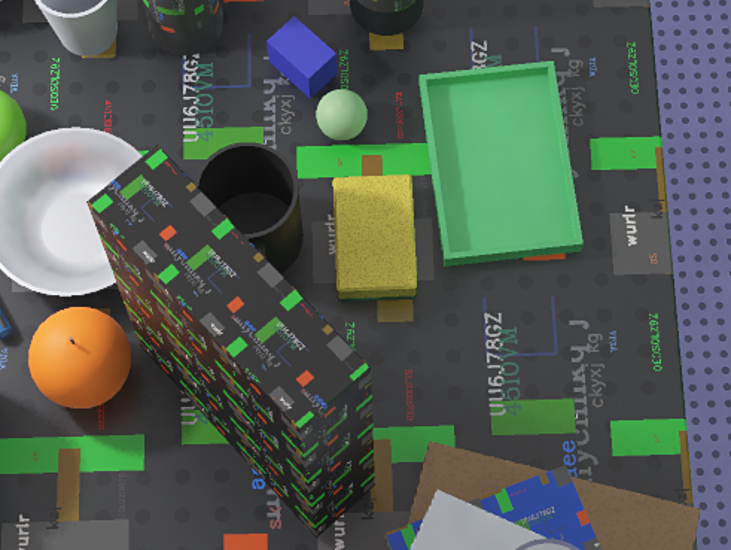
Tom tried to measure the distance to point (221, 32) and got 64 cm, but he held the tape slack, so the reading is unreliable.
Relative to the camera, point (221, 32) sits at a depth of 161 cm.
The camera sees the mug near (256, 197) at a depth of 156 cm.
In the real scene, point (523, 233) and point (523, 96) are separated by 12 cm, point to point.
